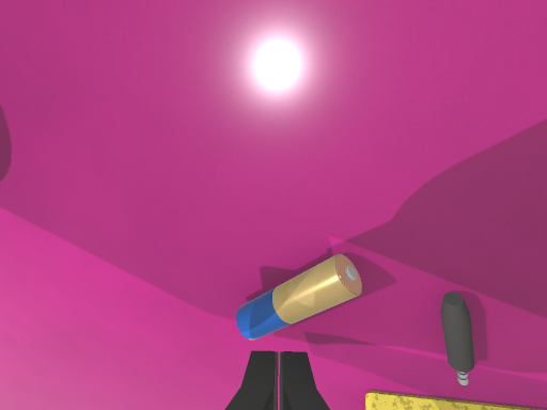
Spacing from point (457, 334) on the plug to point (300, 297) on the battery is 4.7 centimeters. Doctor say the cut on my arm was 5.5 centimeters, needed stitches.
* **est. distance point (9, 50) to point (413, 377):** 16.6 centimeters
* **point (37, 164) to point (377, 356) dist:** 13.6 centimeters
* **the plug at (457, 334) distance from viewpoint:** 8.7 centimeters
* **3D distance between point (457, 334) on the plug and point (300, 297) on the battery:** 4.7 centimeters
